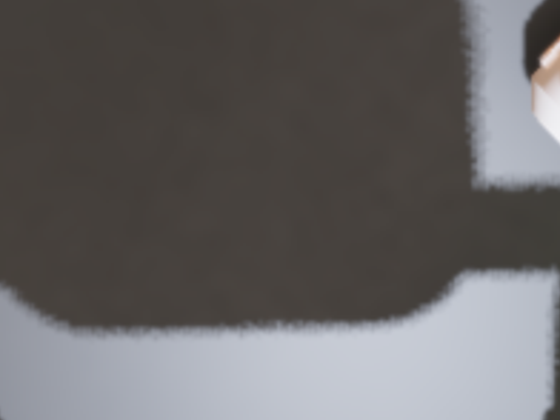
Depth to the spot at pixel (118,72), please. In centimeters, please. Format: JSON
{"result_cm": 11.9}
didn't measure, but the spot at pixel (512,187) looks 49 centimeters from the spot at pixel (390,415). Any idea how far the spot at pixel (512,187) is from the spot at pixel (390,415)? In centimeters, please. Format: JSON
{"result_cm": 4.4}
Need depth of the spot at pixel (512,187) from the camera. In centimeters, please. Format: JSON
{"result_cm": 12.2}
